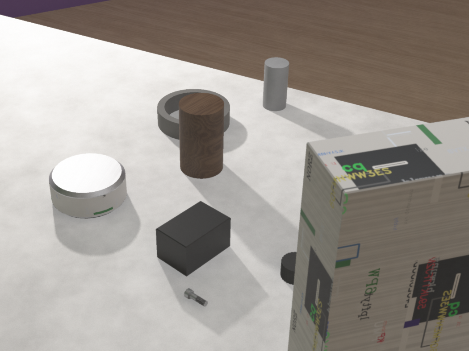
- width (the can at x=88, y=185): 3 inches
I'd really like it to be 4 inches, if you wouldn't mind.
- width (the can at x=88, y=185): 3 inches
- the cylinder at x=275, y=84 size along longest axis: 3 inches
